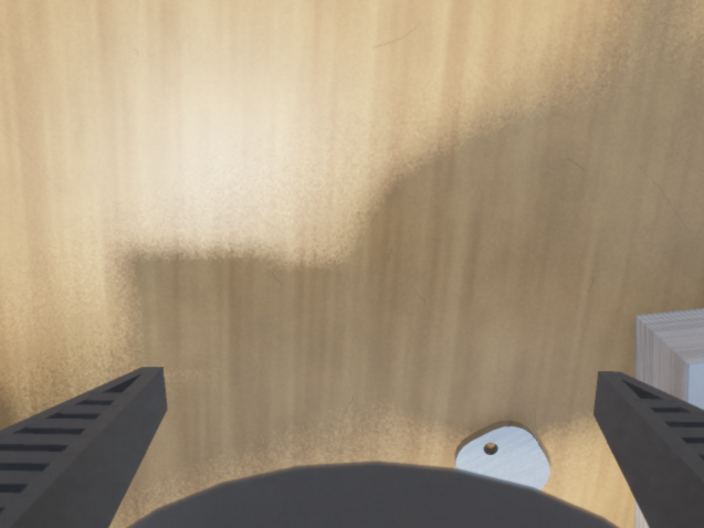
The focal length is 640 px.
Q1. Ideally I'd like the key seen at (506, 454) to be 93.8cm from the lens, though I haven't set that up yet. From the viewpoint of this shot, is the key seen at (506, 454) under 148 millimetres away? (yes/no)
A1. No

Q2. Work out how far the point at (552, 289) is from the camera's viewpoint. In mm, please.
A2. 166 millimetres, roughly.

